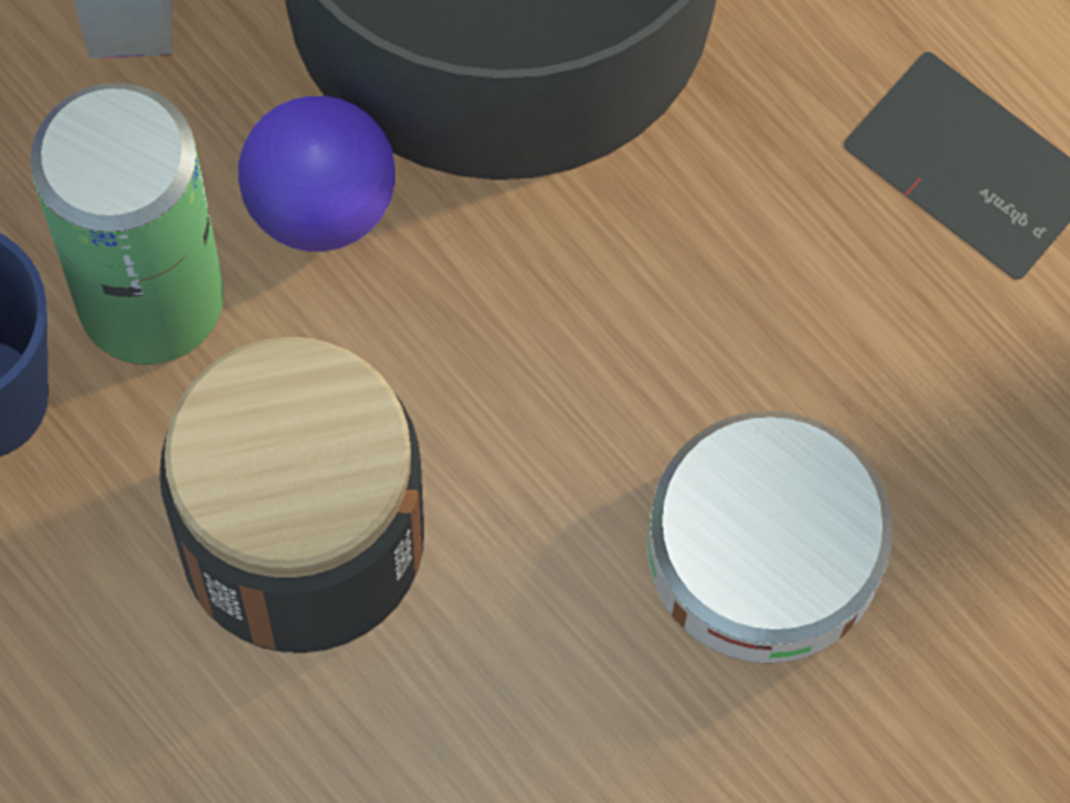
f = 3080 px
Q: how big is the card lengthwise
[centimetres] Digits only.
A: 8.5
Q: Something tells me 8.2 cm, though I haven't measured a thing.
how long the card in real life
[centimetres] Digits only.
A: 8.5
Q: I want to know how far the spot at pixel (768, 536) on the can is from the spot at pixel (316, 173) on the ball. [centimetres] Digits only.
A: 20.5
